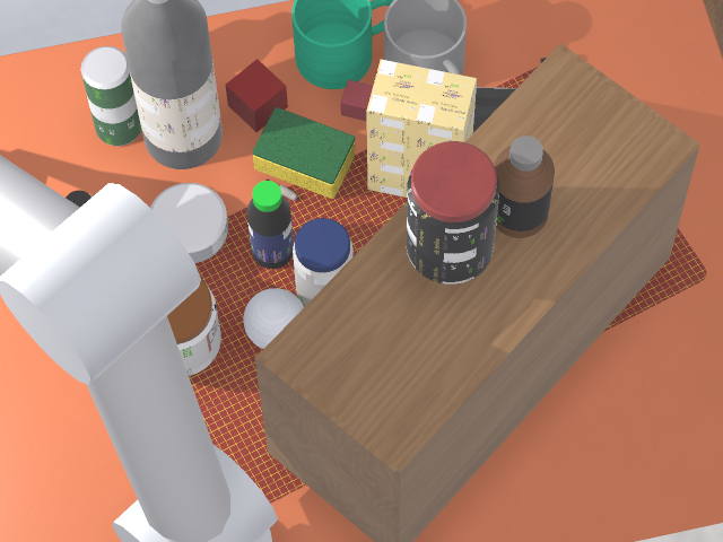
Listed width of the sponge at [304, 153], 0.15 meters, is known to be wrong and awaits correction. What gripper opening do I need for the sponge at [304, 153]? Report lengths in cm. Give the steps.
Distance: about 240.9 cm
Edge pixels: (292, 183), (315, 122)
Span in the image = sqrt((315 - 292)^2 + (183 - 122)^2) = 65 px
Focal length: about 2200 px
Physical span = distance * span in the image / focal length = 240.9 * 65 / 2200 = 7.1 cm
